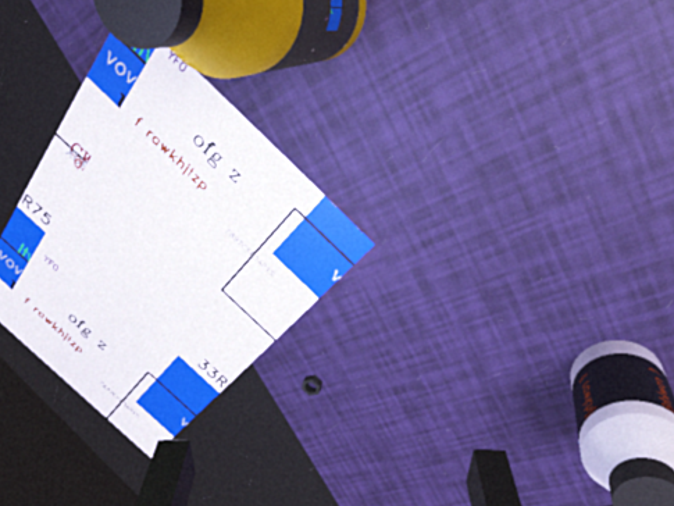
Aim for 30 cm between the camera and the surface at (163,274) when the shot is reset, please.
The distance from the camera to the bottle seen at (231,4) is 18.9 cm.
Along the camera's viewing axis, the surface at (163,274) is 41.5 cm out.
